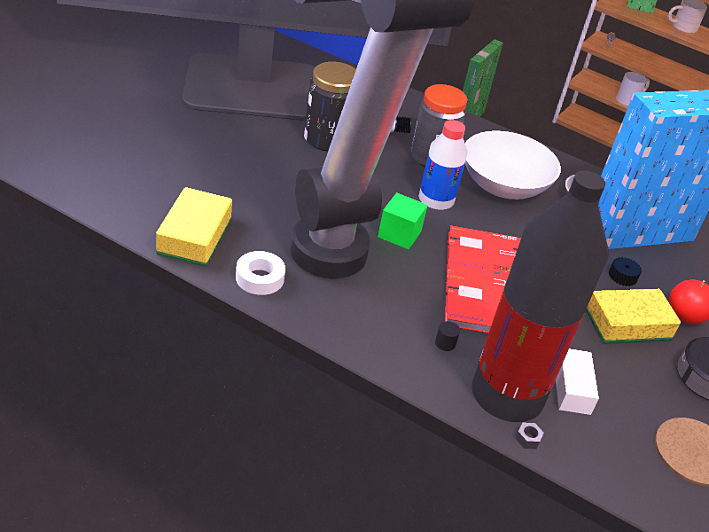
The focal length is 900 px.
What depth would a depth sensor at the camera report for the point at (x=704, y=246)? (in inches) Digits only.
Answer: 52.5
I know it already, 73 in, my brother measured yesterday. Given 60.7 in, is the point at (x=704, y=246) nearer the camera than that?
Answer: no
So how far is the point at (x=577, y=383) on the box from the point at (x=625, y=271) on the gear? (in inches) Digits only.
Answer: 13.9
